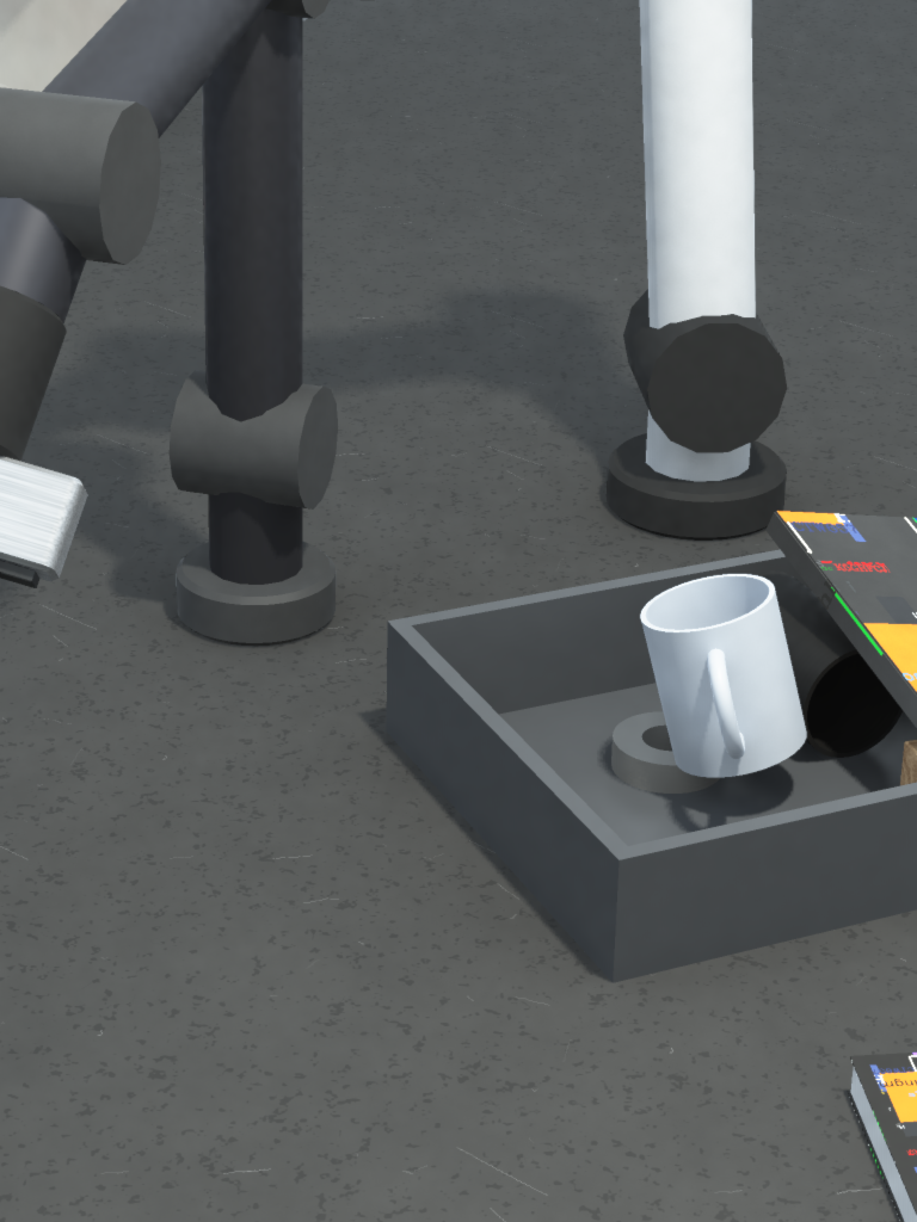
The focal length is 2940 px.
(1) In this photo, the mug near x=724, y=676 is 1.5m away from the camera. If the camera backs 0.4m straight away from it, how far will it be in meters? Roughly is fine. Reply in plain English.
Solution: That would be 1.9m.
